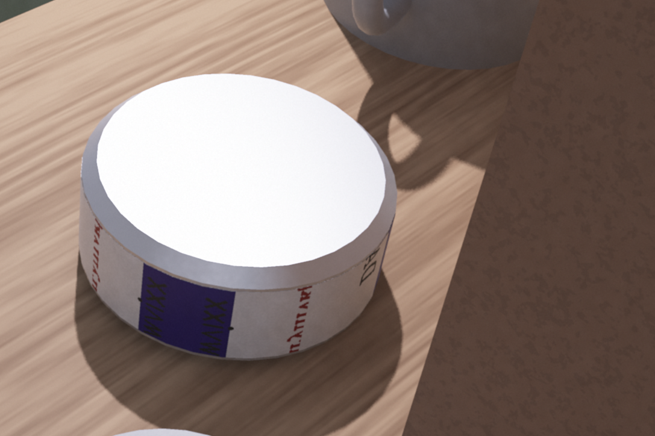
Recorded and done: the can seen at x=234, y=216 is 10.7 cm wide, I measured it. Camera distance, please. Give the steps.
Physical size = 10.7 cm (given)
Endpoints: (79, 205), (391, 229)
Size in the image = sqrt((391 - 79)^2 + (229 - 205)^2) = 313 px
Focal length: about 1310 px
Distance from the camera = focal length * physical size / size in the image = 1310 * 10.7 / 313 = 44.8 cm
